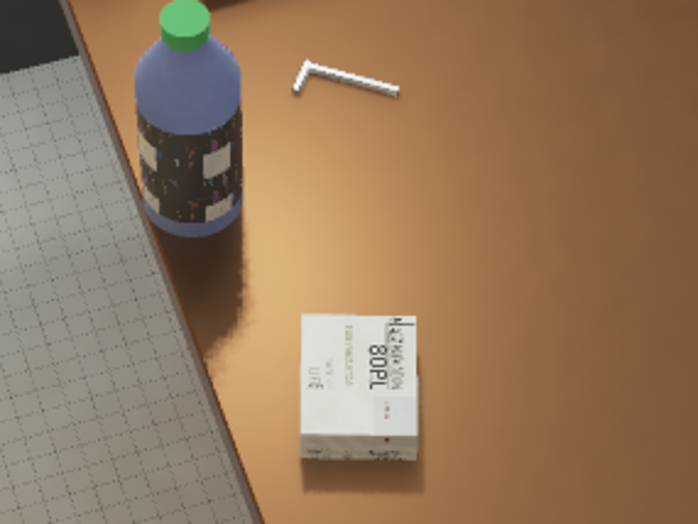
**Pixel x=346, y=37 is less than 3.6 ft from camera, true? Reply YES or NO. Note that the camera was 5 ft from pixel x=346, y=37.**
NO

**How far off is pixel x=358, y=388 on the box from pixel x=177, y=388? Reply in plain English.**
Measured in 3D, the distance from pixel x=358, y=388 on the box to pixel x=177, y=388 is 2.8 ft.

